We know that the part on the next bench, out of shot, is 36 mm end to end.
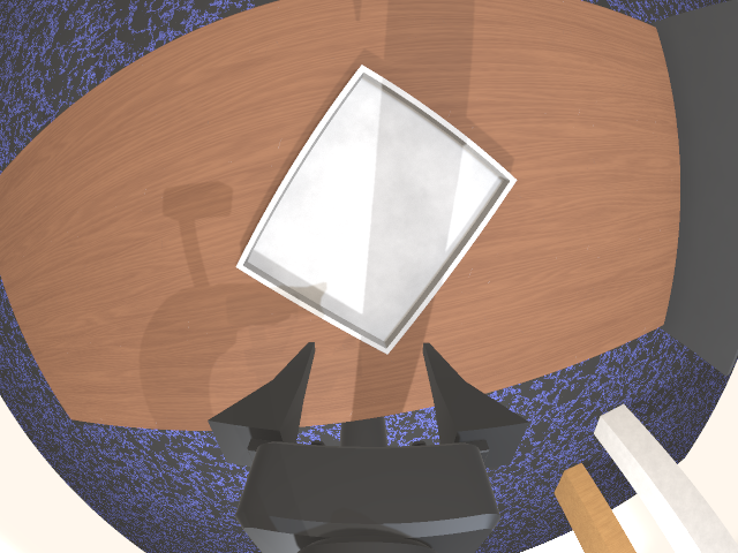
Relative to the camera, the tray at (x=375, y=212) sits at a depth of 335 mm.
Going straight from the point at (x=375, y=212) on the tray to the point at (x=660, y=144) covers 496 mm.
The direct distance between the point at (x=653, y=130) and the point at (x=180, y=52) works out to 692 mm.
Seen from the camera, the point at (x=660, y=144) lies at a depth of 310 mm.
